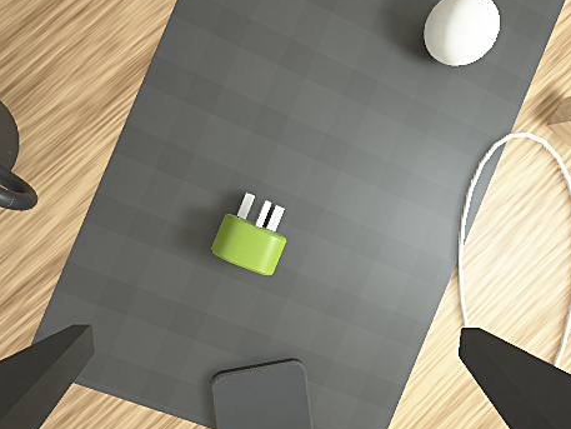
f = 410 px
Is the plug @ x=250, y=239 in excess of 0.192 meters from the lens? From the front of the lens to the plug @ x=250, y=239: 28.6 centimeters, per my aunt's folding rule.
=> Yes
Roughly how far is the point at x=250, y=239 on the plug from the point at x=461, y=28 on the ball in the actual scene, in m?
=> 0.208 meters
